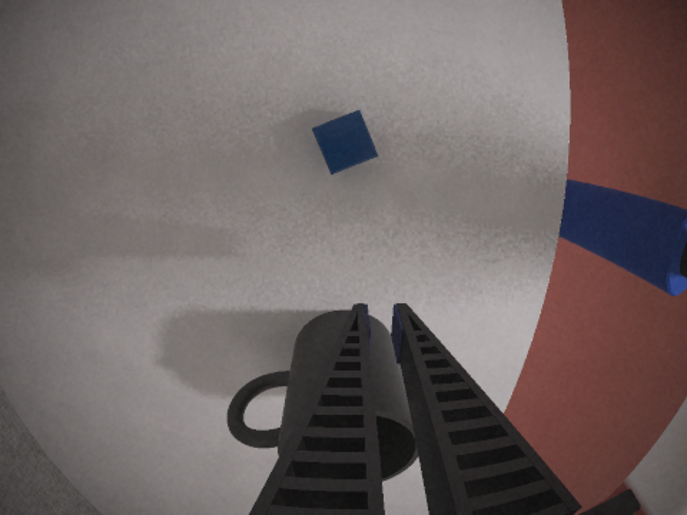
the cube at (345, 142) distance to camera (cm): 13
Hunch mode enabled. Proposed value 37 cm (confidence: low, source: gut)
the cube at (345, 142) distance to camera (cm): 13
